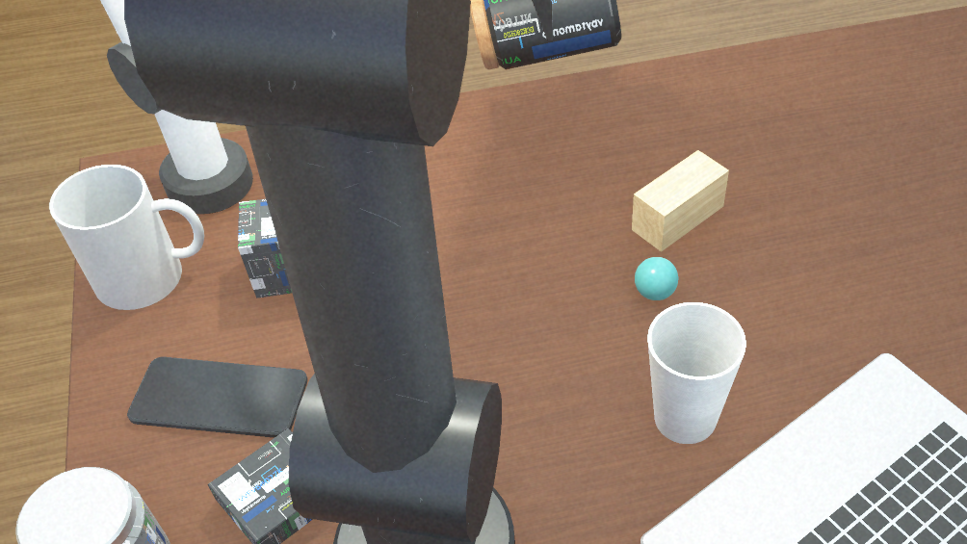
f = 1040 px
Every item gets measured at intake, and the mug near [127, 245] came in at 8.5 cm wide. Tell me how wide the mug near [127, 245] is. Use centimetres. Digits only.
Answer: 8.5
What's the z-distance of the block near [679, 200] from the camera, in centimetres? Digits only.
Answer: 82.8
